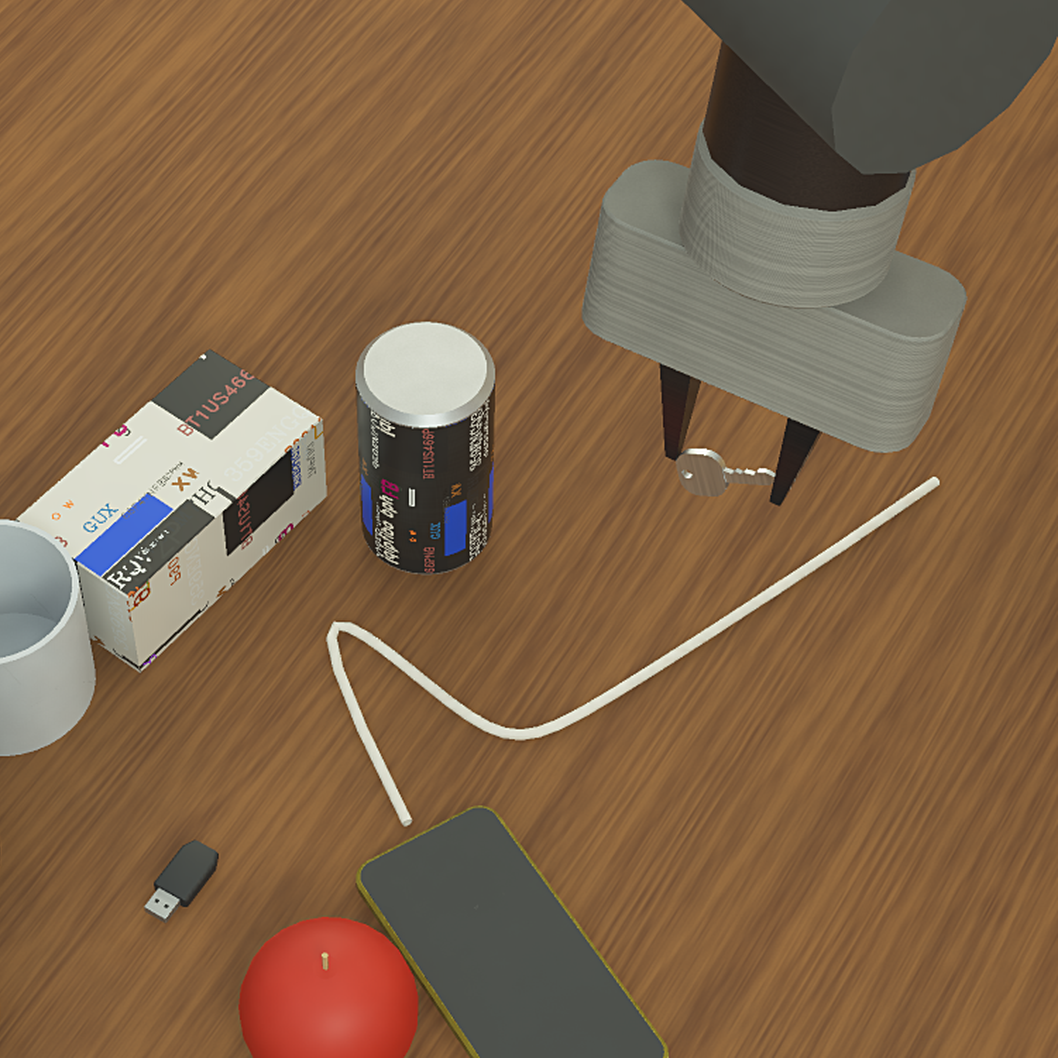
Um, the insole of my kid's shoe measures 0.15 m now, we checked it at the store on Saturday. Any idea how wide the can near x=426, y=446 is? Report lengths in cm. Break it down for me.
Distance ~ 127.6 cm
Opposite edges: (359, 447), (493, 447)
Span in pixels = 493 - 359 = 134 px
Focal length ~ 2670 px
True span = distance * span in pixels / focal length = 127.6 * 134 / 2670 = 6.4 cm
